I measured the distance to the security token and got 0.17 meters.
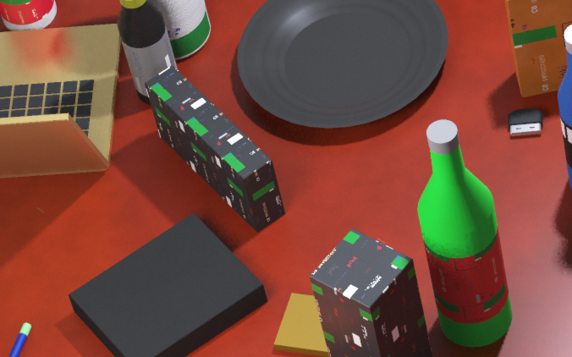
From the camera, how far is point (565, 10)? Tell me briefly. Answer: Estimated at 3.3 meters.
